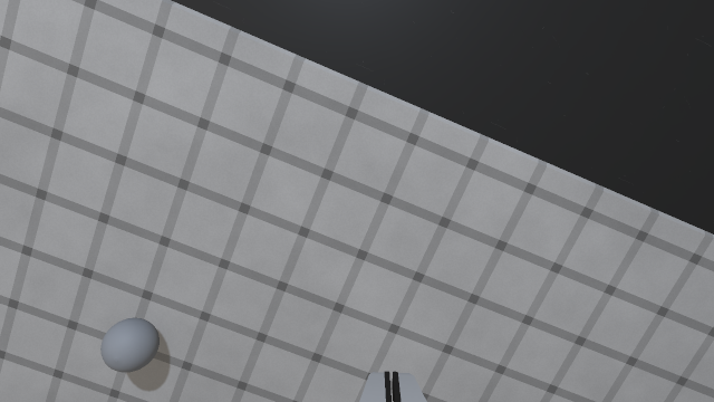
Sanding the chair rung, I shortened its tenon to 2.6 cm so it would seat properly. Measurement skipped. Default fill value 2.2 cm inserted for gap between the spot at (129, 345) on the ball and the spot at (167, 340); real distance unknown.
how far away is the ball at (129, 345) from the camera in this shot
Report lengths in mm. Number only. 200
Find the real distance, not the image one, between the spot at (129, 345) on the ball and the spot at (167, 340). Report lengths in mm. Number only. 27
